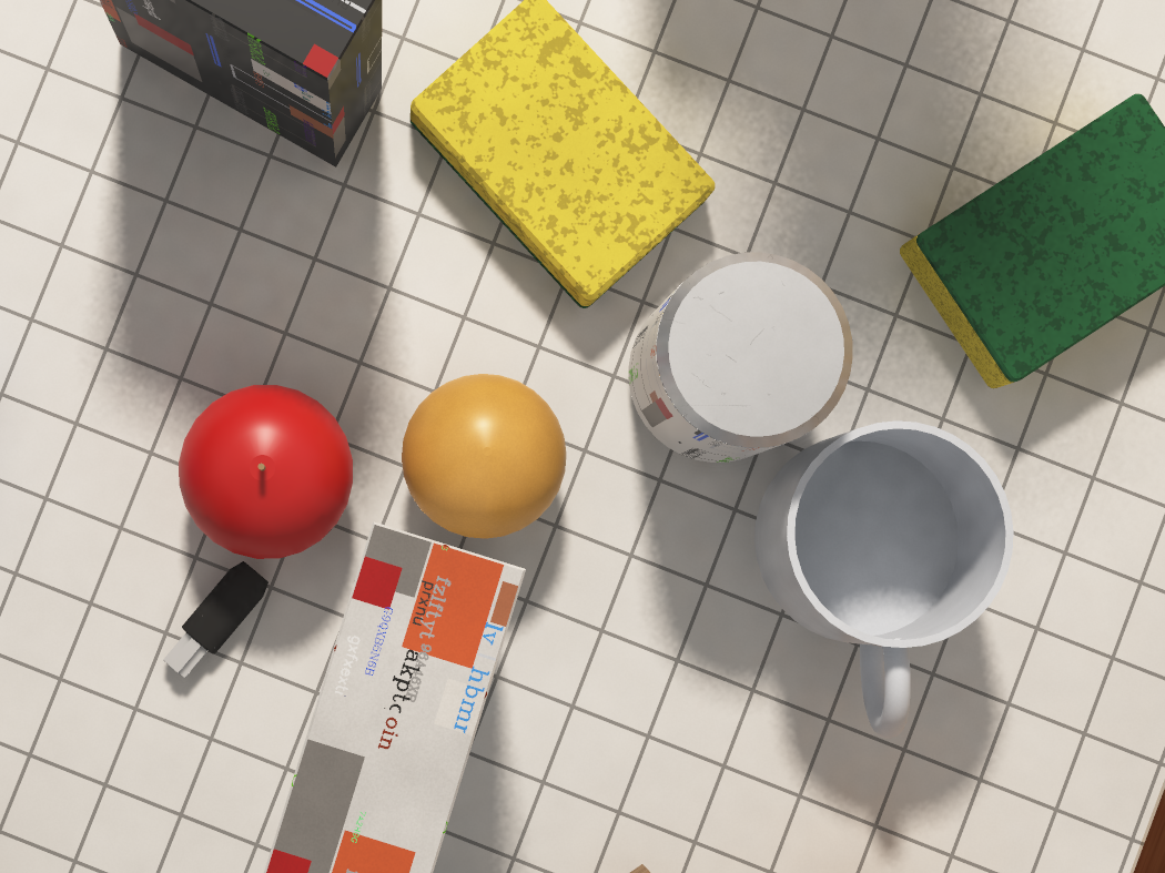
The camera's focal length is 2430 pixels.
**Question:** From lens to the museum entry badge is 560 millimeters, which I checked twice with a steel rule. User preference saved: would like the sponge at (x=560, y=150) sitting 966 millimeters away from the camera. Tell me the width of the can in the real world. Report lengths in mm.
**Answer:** 73 millimeters

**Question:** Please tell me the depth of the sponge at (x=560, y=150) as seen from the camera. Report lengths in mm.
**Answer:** 993 millimeters

